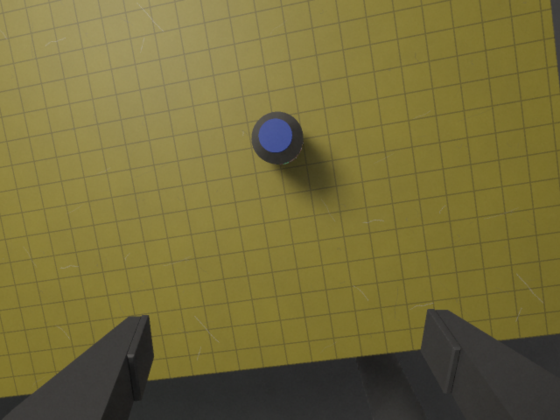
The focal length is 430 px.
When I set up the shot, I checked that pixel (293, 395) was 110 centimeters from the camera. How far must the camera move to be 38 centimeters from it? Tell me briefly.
Going by the figure you gave, it's 72 centimeters.
